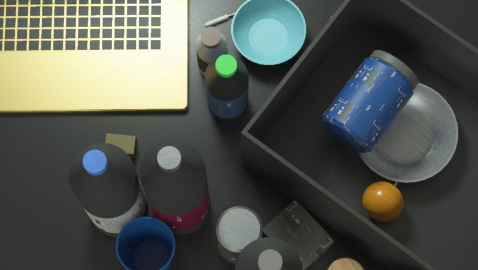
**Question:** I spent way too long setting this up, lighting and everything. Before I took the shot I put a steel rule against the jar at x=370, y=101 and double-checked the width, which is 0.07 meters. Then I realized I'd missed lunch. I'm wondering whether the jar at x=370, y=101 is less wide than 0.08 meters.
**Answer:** Yes.

